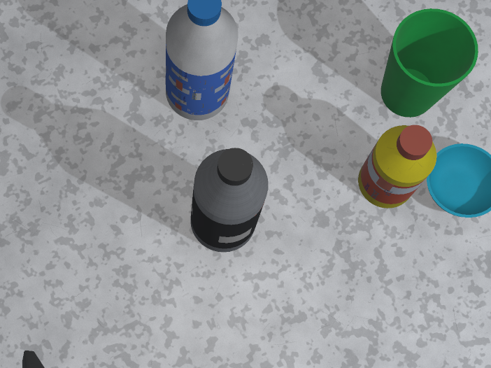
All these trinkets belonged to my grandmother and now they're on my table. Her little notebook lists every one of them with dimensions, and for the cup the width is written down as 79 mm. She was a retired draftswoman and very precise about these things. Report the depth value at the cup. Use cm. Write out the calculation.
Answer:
Real span: about 7.9 cm (given)
Edge pixels: (396, 29), (449, 90)
Span in pixels = sqrt((449 - 396)^2 + (90 - 29)^2) = 81 px
Focal length: about 940 px
Distance = focal length * real span / span in pixels = 940 * 7.9 / 81 = 91.7 cm
